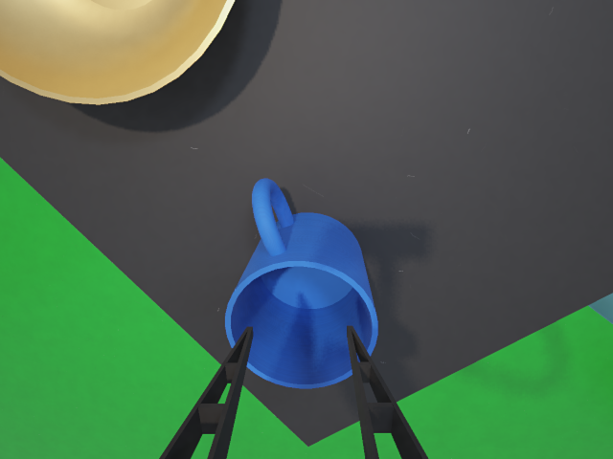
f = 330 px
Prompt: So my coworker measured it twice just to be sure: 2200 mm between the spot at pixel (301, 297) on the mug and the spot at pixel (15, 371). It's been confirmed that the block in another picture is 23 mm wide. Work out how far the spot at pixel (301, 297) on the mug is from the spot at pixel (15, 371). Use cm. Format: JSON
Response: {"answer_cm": 220}

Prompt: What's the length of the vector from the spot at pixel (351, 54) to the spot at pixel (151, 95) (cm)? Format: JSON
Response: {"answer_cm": 16.6}

